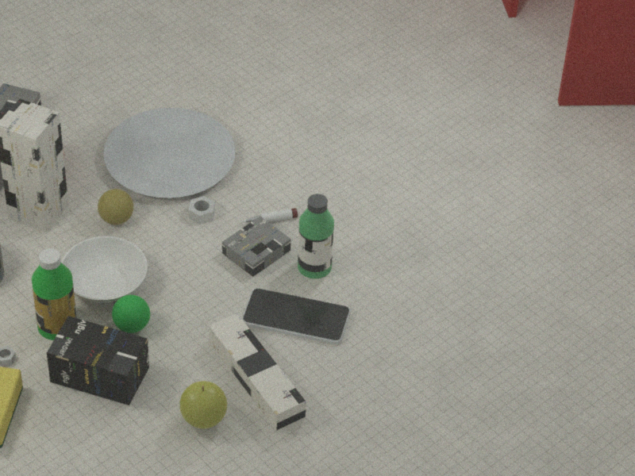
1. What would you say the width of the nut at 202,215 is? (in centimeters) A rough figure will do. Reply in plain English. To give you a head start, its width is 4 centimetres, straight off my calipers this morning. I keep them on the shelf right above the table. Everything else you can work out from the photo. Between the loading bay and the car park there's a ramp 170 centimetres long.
4 centimetres
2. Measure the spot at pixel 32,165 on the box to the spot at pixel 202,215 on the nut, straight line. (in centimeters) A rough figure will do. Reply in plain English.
Straight line: 28 centimetres.
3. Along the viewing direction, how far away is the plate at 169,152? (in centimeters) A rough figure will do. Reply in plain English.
That's 289 centimetres.
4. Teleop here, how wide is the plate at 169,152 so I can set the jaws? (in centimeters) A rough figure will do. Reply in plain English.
21 centimetres
